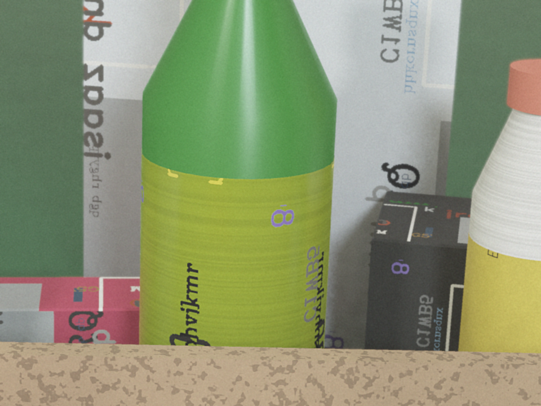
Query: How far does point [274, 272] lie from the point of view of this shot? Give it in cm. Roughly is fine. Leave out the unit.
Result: 44
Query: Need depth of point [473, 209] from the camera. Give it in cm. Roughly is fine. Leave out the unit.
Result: 47
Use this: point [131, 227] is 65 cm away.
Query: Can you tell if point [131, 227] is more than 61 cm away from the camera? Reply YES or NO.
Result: YES.
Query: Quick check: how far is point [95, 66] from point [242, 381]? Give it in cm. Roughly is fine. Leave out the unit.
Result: 24
